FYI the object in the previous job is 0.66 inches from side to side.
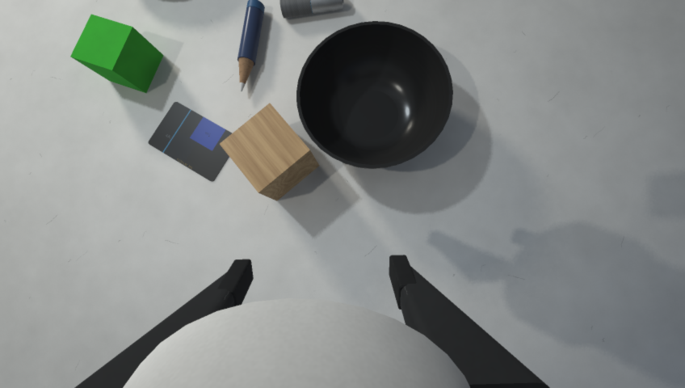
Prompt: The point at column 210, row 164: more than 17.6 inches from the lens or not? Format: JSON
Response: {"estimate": false}

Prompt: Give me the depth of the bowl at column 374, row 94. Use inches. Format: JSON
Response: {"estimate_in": 12.5}

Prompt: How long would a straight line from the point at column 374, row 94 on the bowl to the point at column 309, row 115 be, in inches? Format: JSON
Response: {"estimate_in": 3}

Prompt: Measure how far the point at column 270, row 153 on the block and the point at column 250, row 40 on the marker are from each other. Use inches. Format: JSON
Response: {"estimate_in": 5.6}

